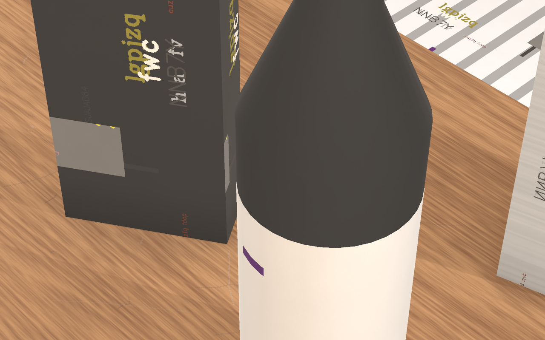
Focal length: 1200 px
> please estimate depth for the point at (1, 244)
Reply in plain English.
About 0.667 m from the camera.
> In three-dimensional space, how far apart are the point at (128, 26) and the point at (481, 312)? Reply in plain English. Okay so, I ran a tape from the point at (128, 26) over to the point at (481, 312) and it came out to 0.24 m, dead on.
Using the given value, 0.24 m.
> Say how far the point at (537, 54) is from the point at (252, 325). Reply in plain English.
1.432 m
